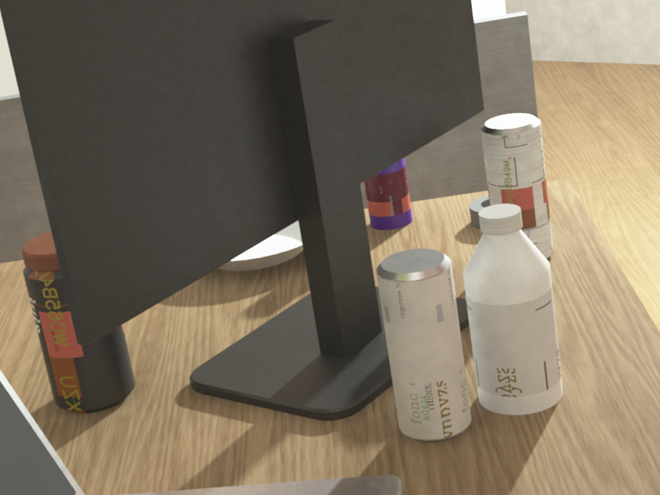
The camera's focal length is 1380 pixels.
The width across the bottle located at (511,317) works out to 61 mm.
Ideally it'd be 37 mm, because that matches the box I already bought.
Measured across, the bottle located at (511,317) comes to 61 mm.
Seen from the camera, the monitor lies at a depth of 1051 mm.
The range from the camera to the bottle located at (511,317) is 991 mm.
